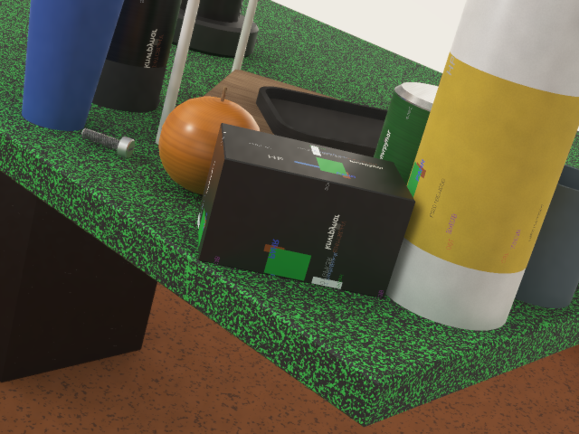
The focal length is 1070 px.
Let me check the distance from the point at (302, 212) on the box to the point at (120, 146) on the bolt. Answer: 19.6 cm.
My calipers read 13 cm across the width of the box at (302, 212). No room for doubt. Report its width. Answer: 13 cm.
